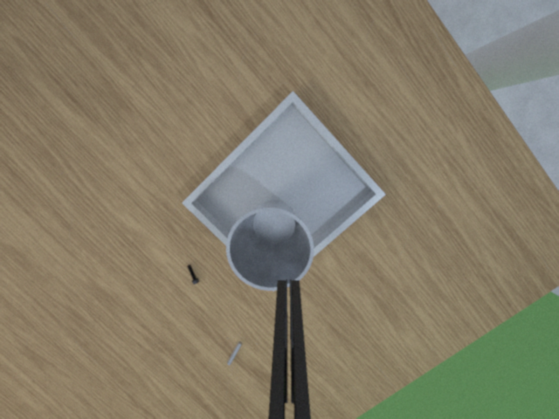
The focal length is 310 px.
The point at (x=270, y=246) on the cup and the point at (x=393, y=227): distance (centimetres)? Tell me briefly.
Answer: Straight line: 14.1 centimeters.
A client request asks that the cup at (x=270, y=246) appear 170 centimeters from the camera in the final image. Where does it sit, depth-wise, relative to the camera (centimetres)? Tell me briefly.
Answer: Estimated at 34.6 centimeters.
